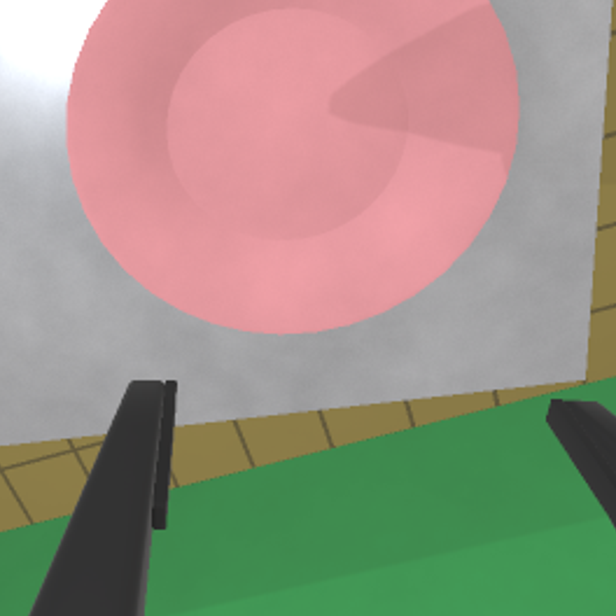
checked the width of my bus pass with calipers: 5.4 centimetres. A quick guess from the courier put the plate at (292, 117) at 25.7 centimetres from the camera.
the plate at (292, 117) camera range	26.9 centimetres
